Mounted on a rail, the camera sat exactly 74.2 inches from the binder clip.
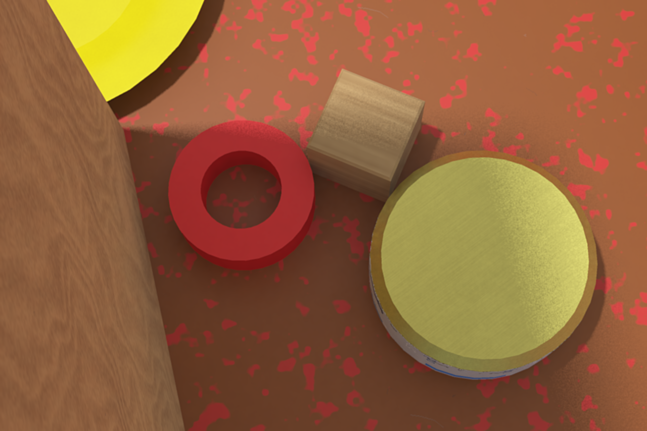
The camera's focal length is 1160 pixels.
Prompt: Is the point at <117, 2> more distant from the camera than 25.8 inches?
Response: No

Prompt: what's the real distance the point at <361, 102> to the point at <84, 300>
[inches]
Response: 6.9

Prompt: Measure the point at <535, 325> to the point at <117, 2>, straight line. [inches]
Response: 8.7

